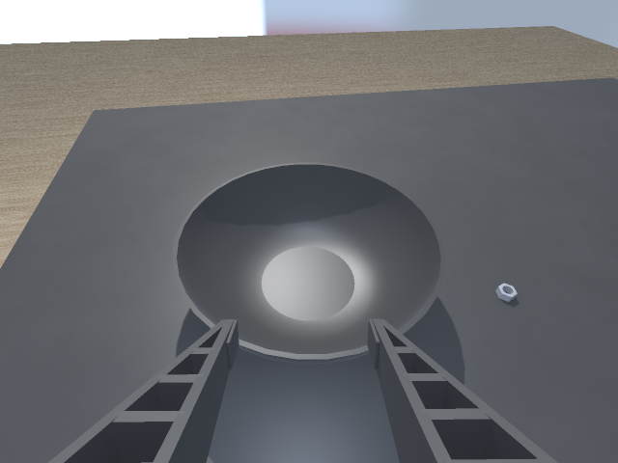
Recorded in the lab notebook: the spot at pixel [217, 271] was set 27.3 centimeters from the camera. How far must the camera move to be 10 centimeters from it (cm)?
17.3 centimeters
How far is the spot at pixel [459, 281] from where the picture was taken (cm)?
29.8 centimeters
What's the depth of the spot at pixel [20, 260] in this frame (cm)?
30.5 centimeters
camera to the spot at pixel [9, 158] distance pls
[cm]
203.6 centimeters
